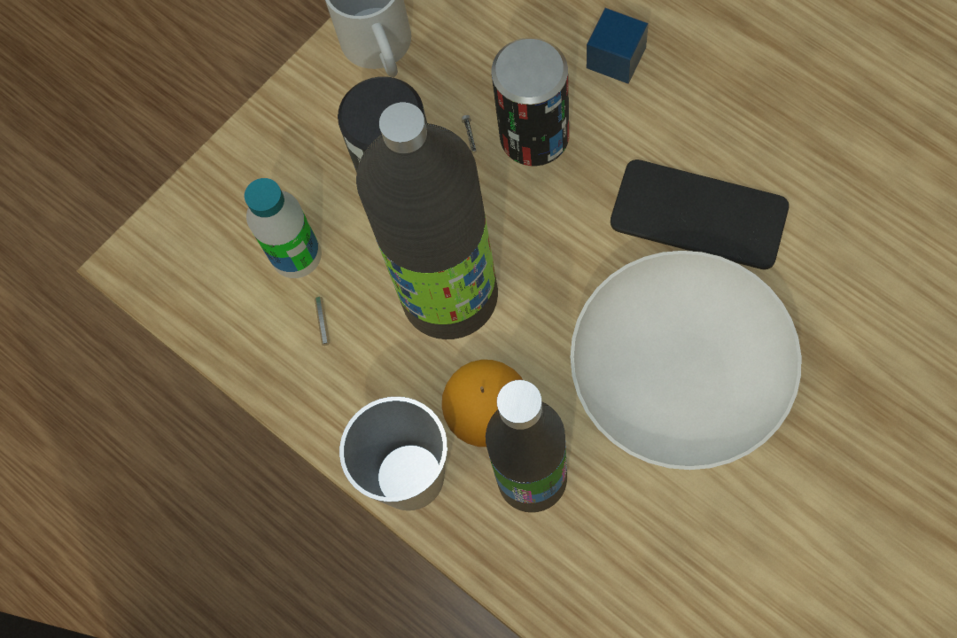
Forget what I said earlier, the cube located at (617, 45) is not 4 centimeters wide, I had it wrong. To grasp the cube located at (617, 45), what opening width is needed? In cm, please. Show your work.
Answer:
Distance ≈ 113.5 cm
Edges: (591, 36), (641, 54)
Size in the image = √((641 − 591)² + (54 − 36)²) = 53 px
Focal length ≈ 1210 px
True size = distance × size in the image / focal length = 113.5 × 53 / 1210 = 5.0 cm
